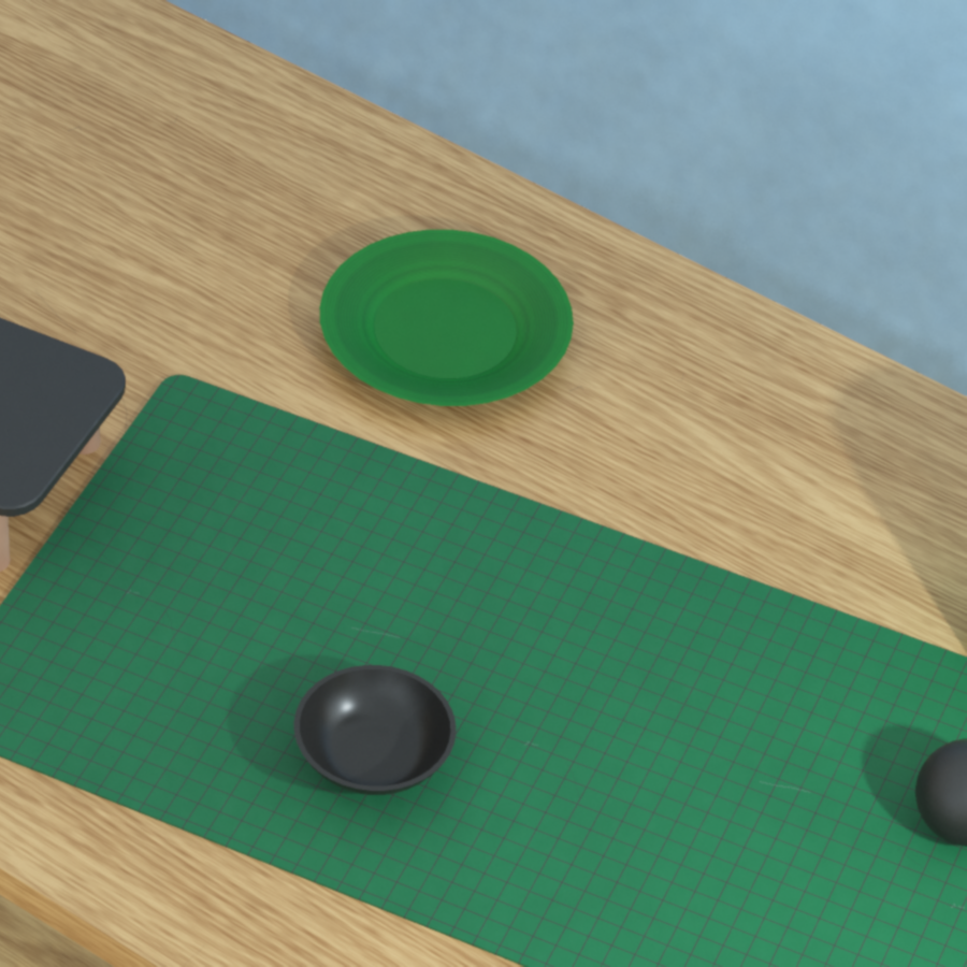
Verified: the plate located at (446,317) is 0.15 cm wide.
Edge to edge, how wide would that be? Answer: It looks closer to 0.15 metres, so I'd double-check that 0.15 cm.
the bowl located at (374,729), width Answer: 0.09 metres
